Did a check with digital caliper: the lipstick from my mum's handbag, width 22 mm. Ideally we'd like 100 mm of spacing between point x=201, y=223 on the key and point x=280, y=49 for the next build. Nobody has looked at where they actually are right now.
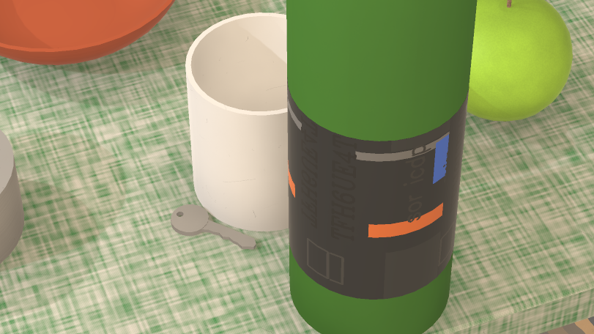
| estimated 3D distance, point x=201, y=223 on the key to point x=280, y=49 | 109 mm |
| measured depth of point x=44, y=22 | 1061 mm |
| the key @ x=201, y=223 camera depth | 939 mm |
